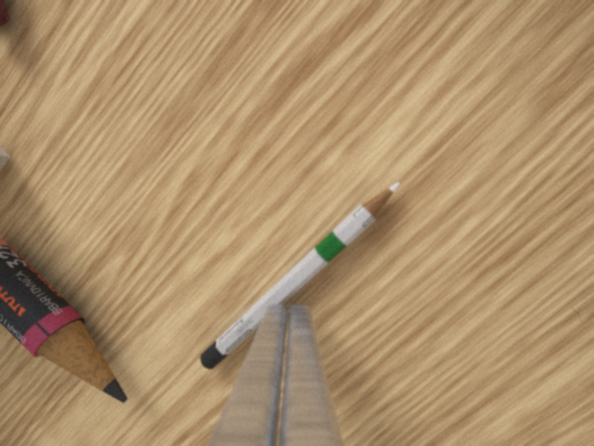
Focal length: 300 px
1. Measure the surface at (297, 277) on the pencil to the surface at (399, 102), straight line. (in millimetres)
about 67 millimetres
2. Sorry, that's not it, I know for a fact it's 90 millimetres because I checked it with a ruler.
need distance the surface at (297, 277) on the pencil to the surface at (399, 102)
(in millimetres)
90 millimetres
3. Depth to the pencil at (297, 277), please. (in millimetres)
about 137 millimetres
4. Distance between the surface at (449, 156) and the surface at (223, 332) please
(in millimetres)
about 138 millimetres
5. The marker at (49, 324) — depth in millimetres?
about 149 millimetres
